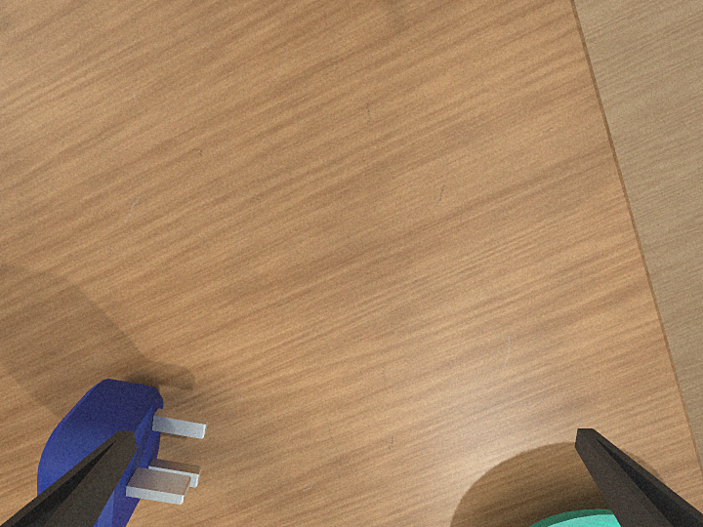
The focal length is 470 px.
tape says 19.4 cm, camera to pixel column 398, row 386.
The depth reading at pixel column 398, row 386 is 19.4 cm.
